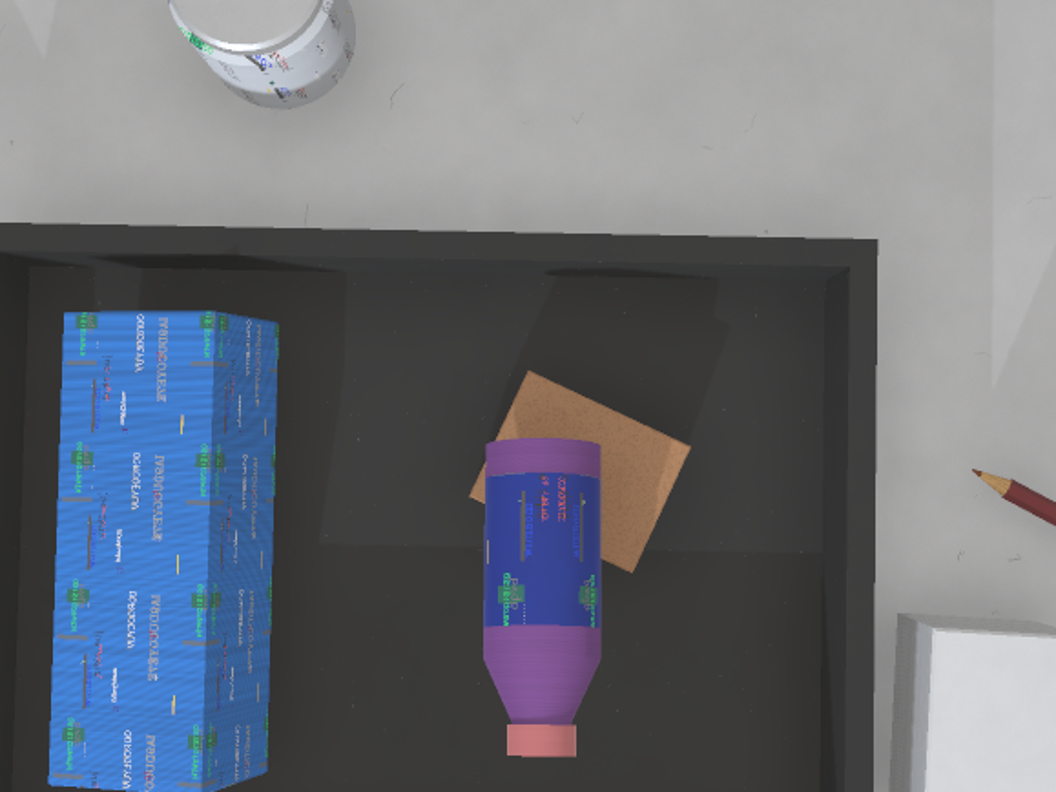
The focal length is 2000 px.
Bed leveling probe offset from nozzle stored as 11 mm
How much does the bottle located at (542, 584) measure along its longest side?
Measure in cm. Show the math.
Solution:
Depth: about 85.6 cm
Edge pixels: (542, 438), (542, 754)
Size in the image = 754 - 438 = 316 px
Physical size = depth * size in the image / focal length = 85.6 * 316 / 2000 = 13.5 cm
